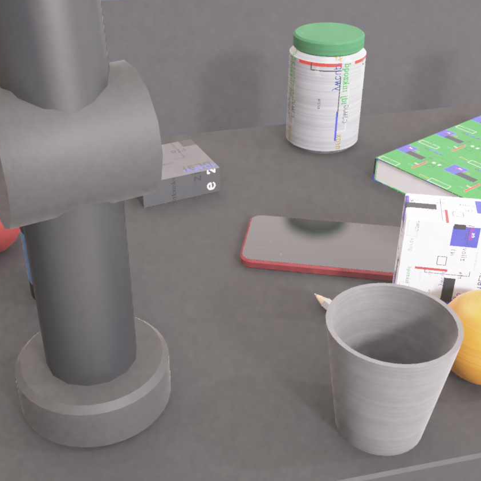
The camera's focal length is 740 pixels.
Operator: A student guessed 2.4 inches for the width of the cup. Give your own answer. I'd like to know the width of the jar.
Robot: 3 inches.
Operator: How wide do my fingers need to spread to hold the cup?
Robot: 2.7 inches.
